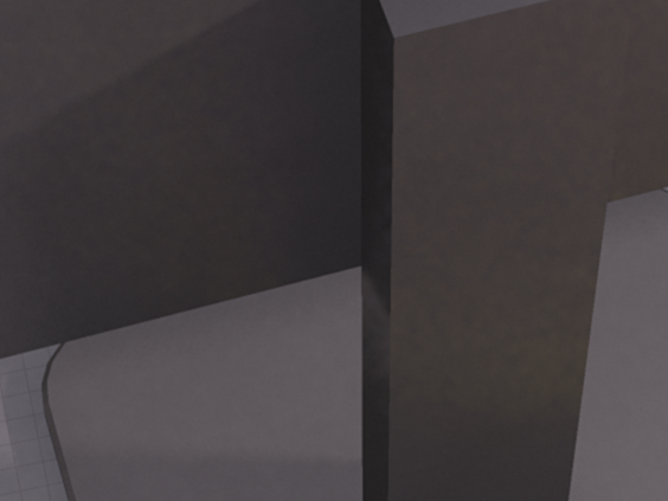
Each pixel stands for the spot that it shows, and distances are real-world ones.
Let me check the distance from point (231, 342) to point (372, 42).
26.1 cm
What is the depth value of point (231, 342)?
87.5 cm
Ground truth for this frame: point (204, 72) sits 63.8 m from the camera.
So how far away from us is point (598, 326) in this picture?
87.7 cm
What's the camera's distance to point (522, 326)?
72.3 cm
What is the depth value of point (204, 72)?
That 63.8 m doesn't fit this picture. I'd estimate 63.8 cm.
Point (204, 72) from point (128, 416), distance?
24.4 cm
